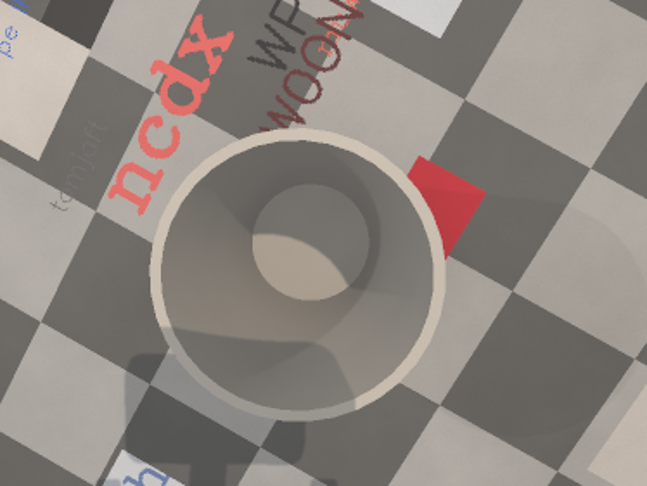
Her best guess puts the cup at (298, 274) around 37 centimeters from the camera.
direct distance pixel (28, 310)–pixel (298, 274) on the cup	12 centimeters
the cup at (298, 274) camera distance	30 centimeters
